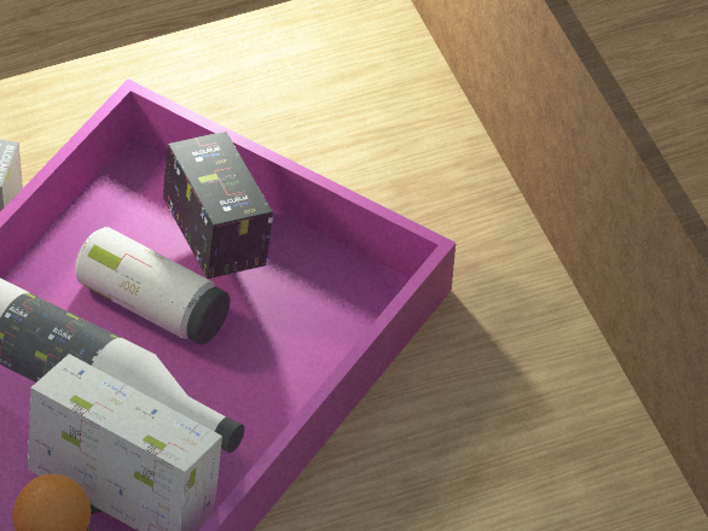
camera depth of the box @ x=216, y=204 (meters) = 2.9
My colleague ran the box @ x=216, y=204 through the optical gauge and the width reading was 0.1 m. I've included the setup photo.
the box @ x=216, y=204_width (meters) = 0.1
